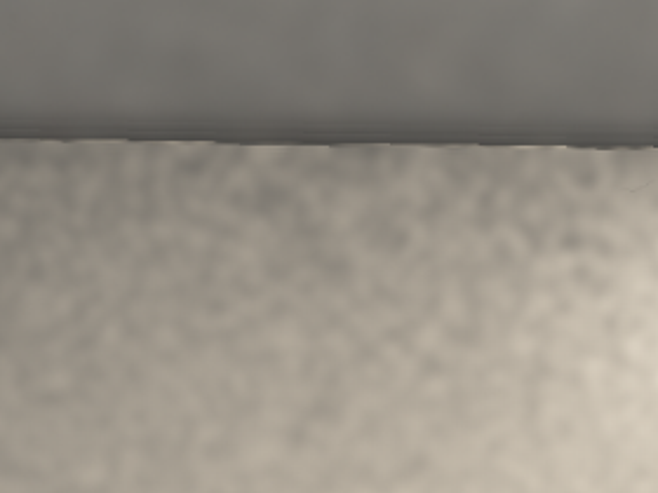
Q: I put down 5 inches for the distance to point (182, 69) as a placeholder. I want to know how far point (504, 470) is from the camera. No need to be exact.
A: about 12 inches
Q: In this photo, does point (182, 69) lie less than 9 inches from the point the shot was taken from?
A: no
